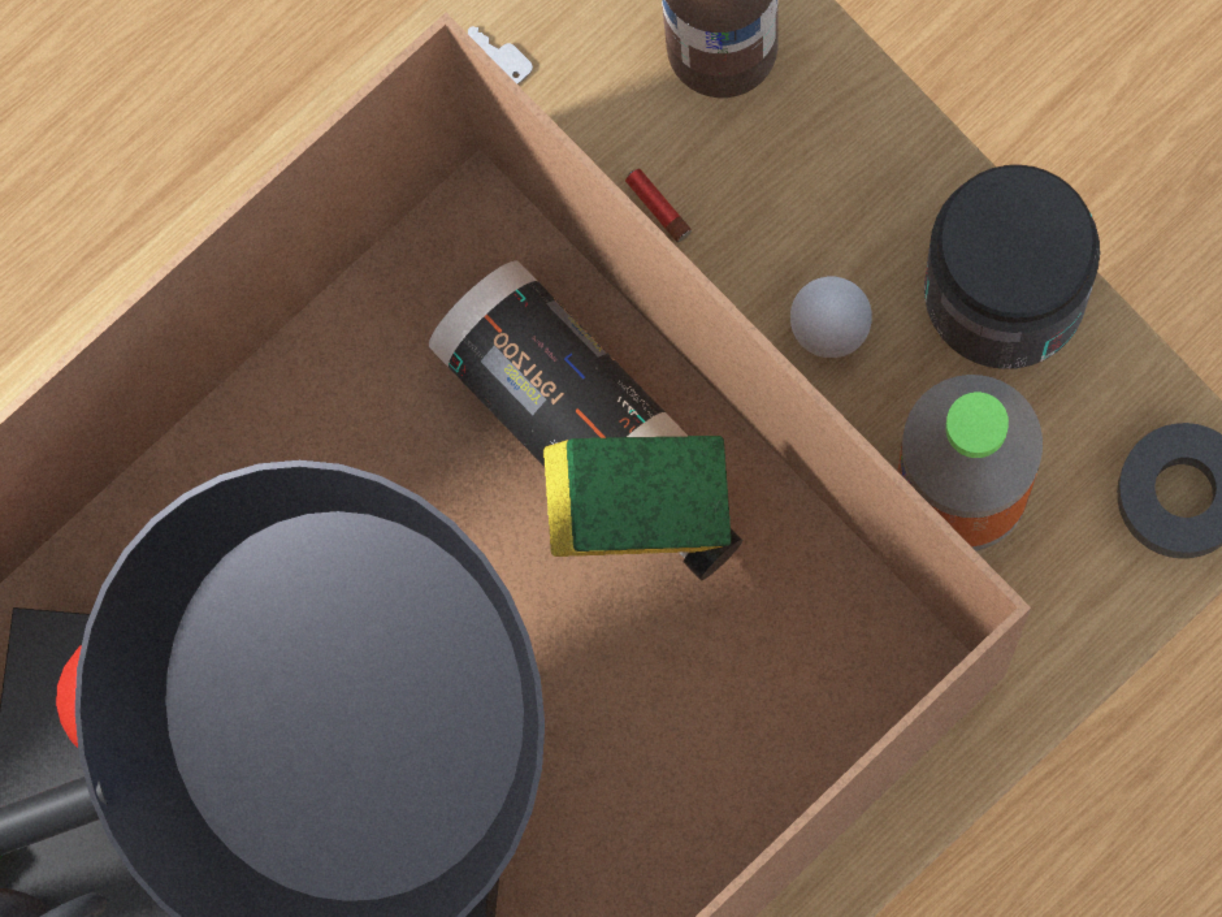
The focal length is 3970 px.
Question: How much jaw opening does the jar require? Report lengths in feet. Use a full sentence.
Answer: The width of the jar is 0.3 ft.

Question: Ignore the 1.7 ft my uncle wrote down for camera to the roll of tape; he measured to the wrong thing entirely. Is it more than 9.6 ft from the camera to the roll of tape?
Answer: No

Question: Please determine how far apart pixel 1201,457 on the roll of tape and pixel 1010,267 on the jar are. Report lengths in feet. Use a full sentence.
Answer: Taking depth into account, pixel 1201,457 on the roll of tape and pixel 1010,267 on the jar are 0.5 ft apart.

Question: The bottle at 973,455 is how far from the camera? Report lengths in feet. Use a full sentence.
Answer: The depth of the bottle at 973,455 is 6.3 ft.

